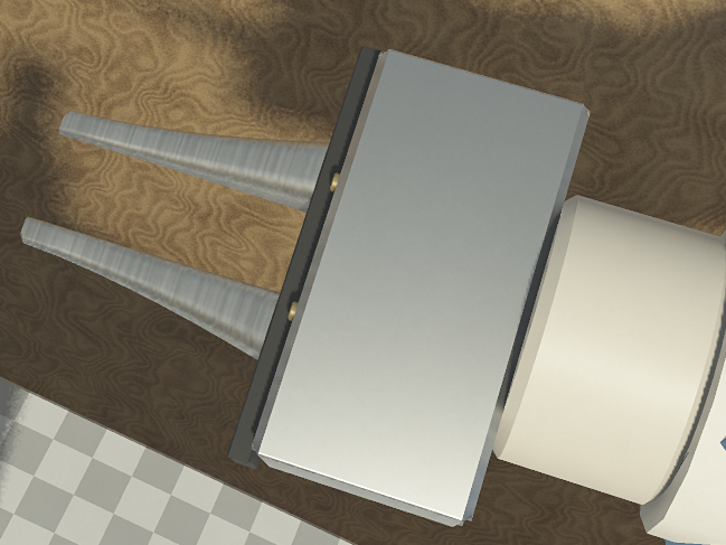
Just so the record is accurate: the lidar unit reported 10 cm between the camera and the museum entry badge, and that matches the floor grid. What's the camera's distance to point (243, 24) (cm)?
Roughly 72 centimeters
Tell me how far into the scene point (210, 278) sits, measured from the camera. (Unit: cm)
Roughly 37 centimeters
